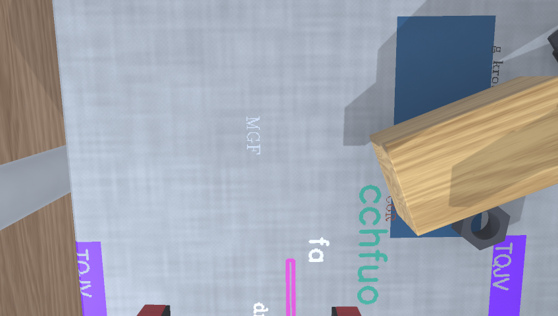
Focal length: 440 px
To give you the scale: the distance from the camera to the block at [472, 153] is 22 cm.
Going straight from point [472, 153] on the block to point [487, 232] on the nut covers 6.9 cm.
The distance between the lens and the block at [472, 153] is 22 cm.
